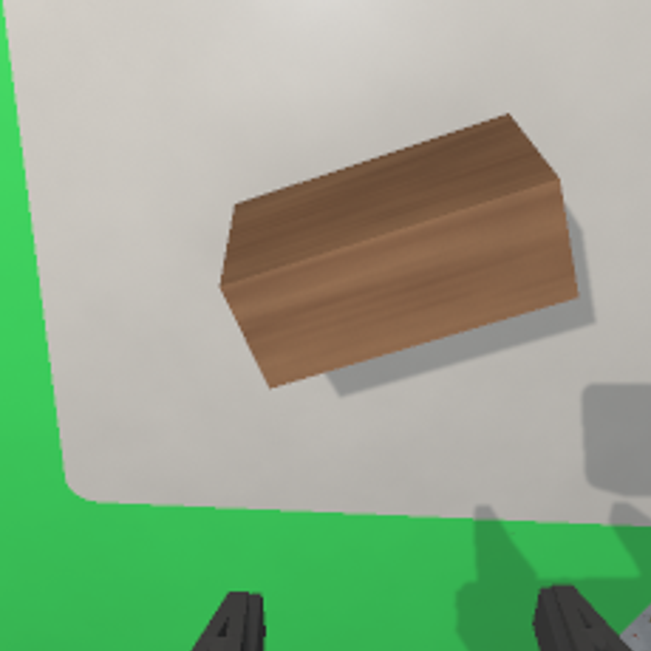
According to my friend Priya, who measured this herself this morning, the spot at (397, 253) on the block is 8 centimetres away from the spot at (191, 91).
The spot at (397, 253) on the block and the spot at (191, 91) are 8 centimetres apart.
